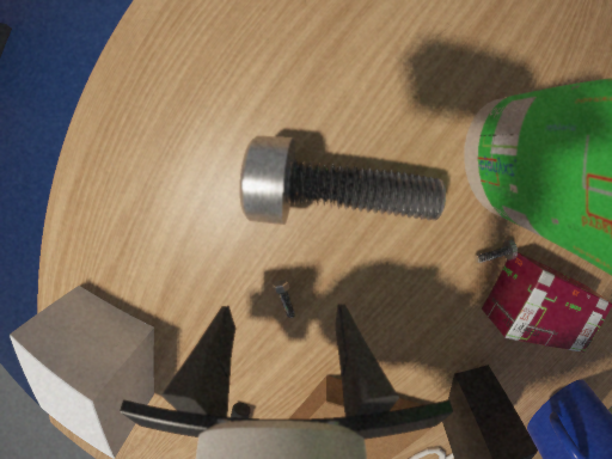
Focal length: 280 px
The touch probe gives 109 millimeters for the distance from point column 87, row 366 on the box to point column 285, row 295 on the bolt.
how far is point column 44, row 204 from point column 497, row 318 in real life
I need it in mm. 1681
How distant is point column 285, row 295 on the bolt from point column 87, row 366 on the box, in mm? 109
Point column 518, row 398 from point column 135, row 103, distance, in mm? 321
